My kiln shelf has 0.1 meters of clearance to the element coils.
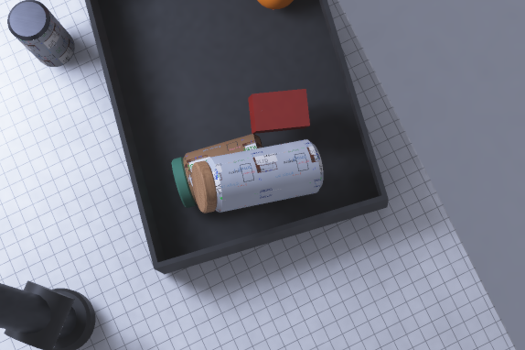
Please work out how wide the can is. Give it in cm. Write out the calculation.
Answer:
Distance ~ 145.8 cm
Edge pixels: (27, 47), (56, 18)
Apparent span = sqrt((56 - 27)**2 + (47 - 18)**2) = 41 px
Focal length ~ 1170 px
Physical span = distance * apparent span / focal length = 145.8 * 41 / 1170 = 5.1 cm
